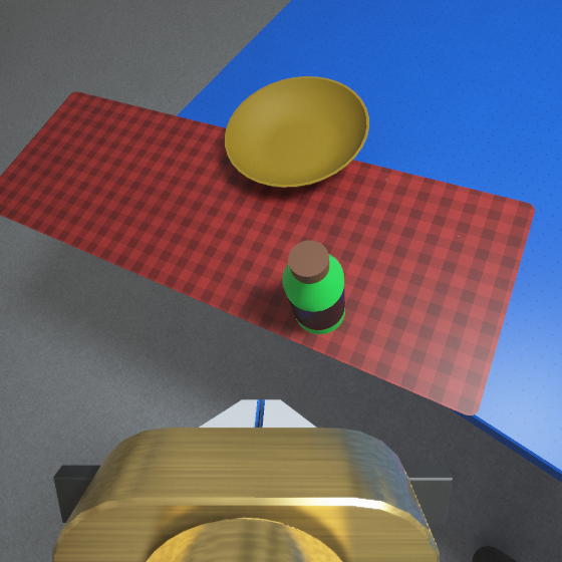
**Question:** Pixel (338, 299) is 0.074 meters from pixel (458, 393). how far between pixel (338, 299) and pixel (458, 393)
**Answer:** 0.074 meters

